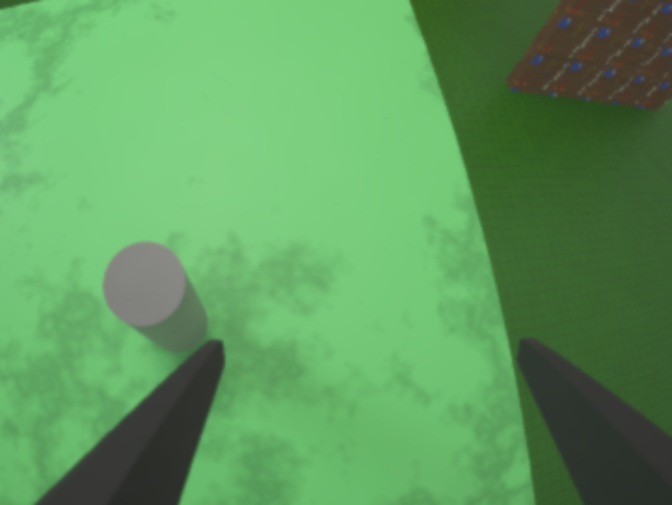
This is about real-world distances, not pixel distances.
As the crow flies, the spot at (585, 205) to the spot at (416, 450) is 112.2 centimetres.
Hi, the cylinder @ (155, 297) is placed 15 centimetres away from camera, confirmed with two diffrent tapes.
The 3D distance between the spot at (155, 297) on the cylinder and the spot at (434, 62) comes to 115.8 centimetres.
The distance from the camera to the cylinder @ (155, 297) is 15 centimetres.
